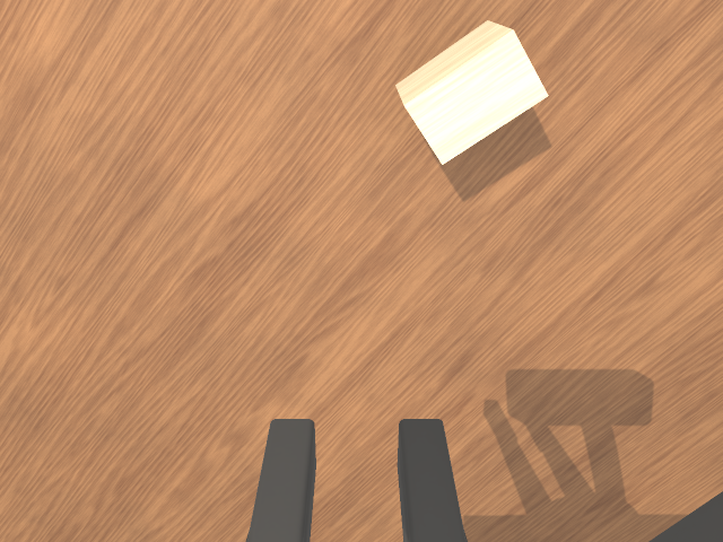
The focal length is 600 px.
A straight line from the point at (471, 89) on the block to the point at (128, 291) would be 0.2 metres long.
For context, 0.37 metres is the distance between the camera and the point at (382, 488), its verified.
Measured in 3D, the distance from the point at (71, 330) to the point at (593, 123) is 0.28 metres.
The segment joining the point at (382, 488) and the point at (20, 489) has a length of 0.22 metres.
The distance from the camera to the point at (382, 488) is 0.37 metres.
